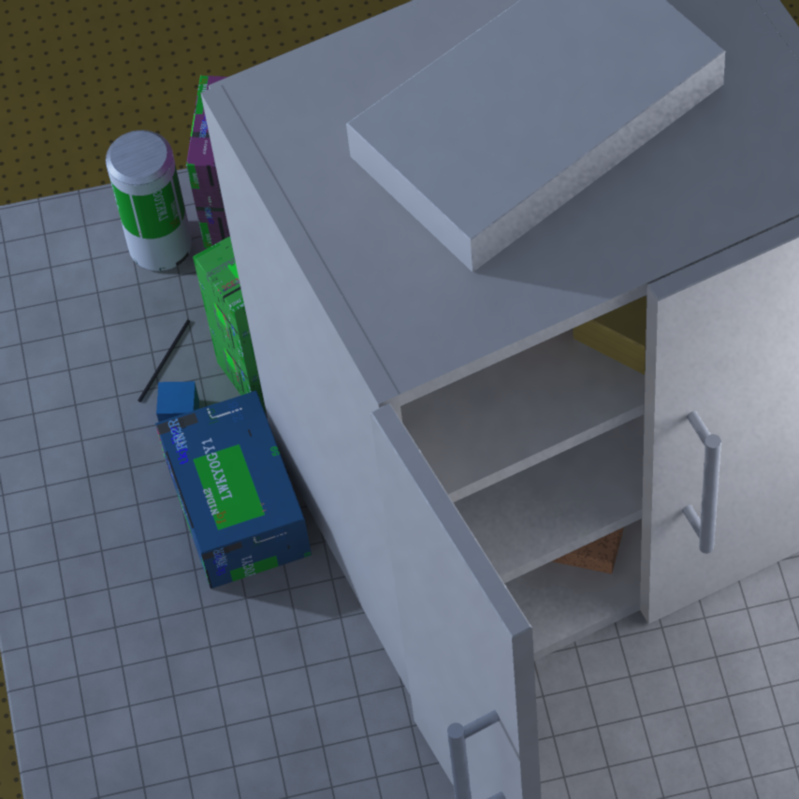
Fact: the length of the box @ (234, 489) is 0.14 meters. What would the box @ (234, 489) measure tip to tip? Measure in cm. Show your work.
Physical size ≈ 14.0 cm, as given
There's nothing to calculate: the length is 14.0 cm.
